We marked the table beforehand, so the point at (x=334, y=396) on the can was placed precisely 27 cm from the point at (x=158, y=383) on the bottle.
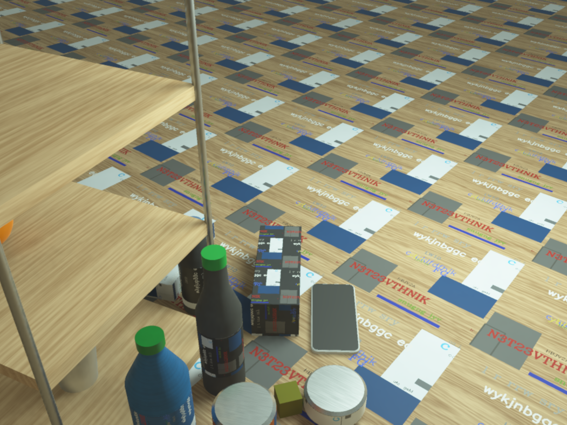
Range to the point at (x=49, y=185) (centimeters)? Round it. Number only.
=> 54
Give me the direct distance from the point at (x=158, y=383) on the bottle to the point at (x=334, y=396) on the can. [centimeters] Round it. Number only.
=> 27
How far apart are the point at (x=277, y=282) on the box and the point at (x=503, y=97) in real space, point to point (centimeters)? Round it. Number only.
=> 115
